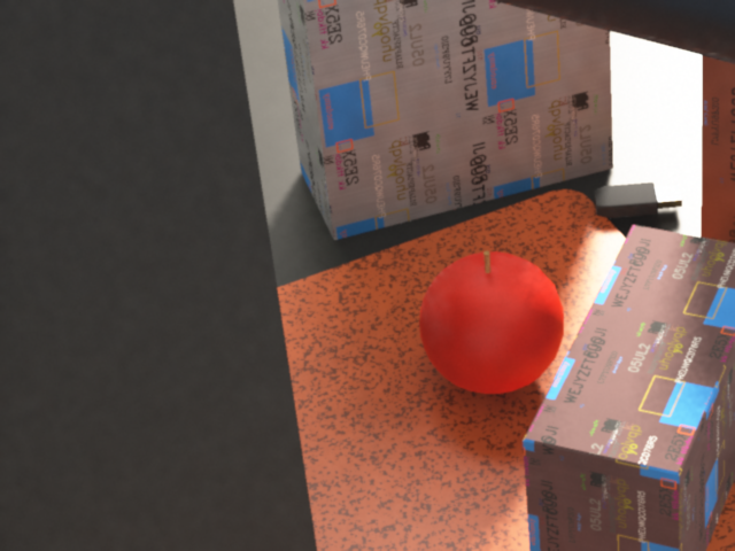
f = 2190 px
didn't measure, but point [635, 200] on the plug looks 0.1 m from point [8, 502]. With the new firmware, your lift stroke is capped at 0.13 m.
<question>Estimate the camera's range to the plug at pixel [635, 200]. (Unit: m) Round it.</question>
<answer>About 1.04 m from the camera.</answer>
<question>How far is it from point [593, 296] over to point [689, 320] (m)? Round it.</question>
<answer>About 0.14 m.</answer>
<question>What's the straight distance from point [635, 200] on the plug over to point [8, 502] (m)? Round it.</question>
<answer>I get 0.39 m.</answer>
